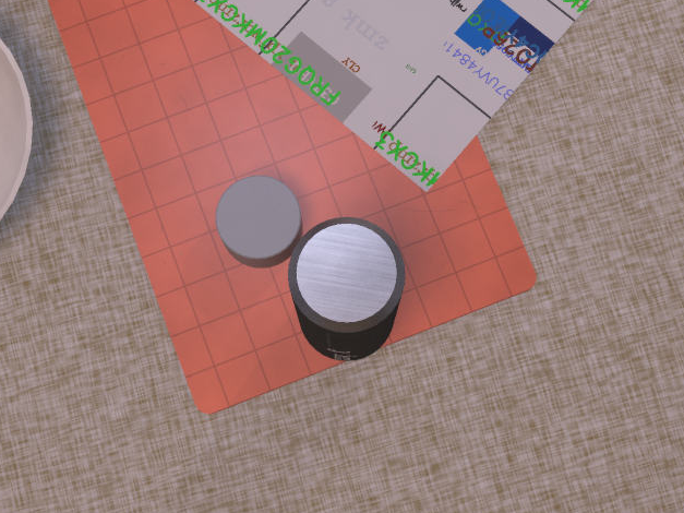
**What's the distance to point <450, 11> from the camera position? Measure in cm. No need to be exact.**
71

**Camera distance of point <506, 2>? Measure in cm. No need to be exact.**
71

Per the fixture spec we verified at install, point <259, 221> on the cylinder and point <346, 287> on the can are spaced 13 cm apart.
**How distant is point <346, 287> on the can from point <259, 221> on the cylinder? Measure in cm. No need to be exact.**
13

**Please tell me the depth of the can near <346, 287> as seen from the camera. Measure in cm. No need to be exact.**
56

